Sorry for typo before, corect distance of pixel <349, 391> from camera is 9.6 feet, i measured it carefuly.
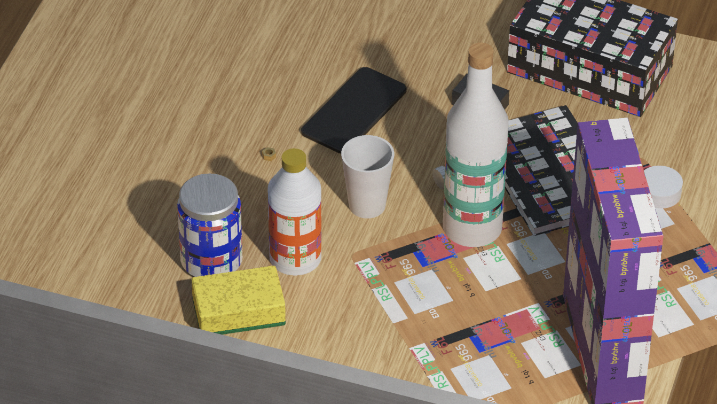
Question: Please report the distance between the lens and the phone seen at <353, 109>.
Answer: 12.3 feet

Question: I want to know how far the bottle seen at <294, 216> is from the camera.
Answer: 11.4 feet

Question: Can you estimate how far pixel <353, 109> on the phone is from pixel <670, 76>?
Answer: 1.4 feet

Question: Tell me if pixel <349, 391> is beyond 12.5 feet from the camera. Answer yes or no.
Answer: no

